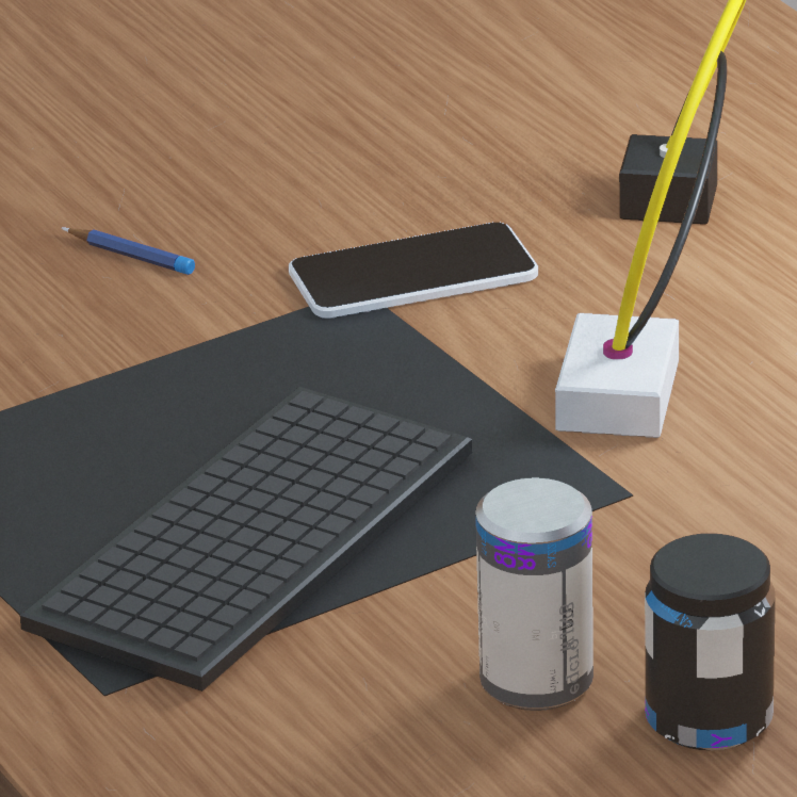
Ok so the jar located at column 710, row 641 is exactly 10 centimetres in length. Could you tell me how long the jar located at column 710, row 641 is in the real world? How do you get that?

Real size = 10.0 cm (as stated)
There's nothing to calculate: the length is 10.0 cm.
